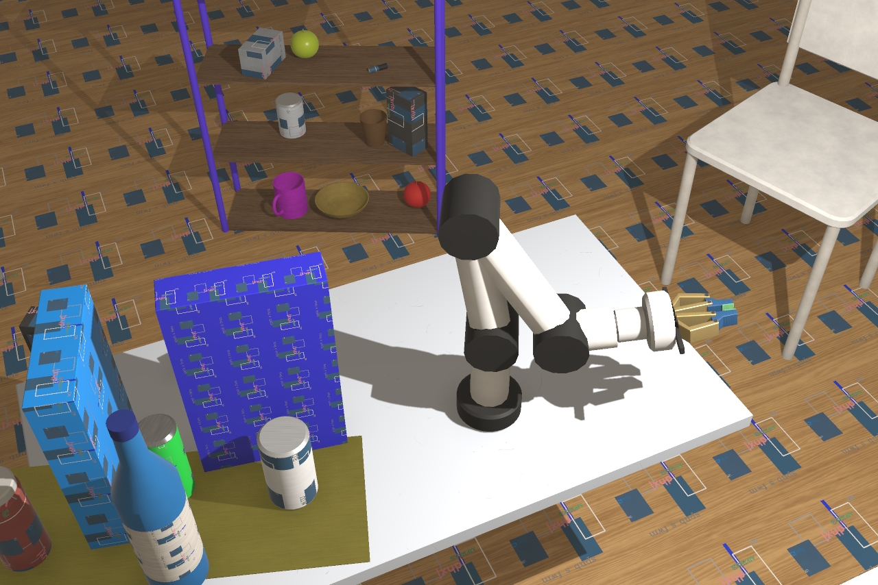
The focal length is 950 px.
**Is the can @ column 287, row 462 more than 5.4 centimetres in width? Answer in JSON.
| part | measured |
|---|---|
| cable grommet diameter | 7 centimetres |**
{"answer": true}

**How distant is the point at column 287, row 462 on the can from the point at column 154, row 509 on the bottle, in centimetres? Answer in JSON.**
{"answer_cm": 18.9}

